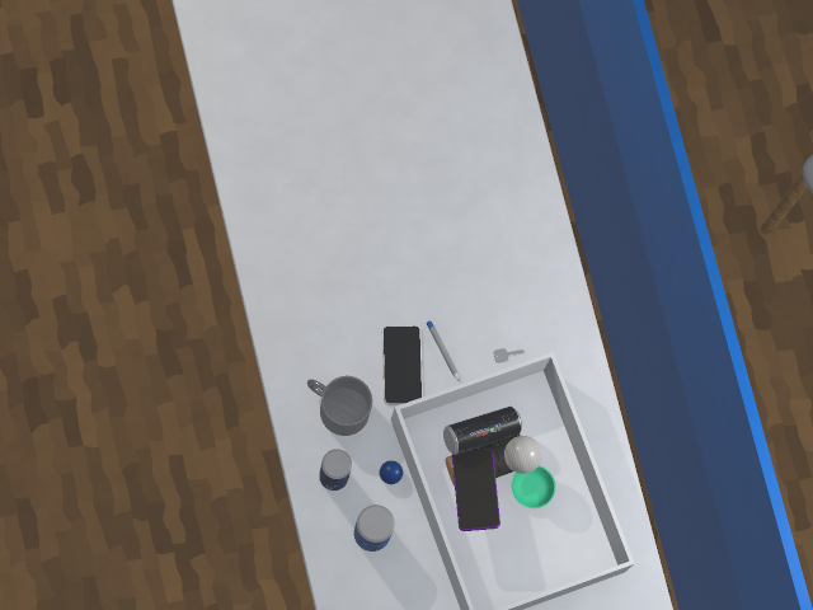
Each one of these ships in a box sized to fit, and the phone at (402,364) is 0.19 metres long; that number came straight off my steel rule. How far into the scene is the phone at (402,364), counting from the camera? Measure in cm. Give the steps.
True size: about 19.0 cm, as given
Opposite edges: (401, 325), (403, 403)
Size in the image = sqrt((403 - 401)^2 + (403 - 325)^2) = 78 px
Focal length: about 2570 px
Distance from the camera = focal length * true size / size in the image = 2570 * 19.0 / 78 = 626.0 cm
